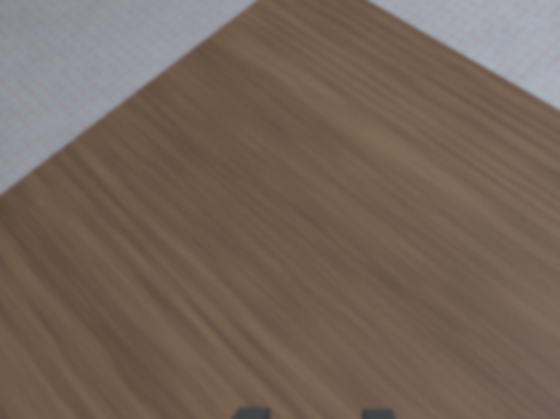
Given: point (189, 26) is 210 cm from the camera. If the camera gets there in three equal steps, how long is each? 70 cm
